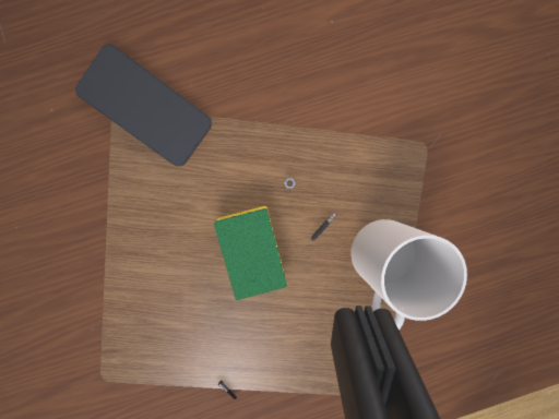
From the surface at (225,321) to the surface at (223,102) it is 29 cm.
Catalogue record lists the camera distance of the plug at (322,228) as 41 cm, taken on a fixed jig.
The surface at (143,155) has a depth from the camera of 39 cm.
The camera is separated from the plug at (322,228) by 41 cm.
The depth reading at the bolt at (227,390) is 43 cm.
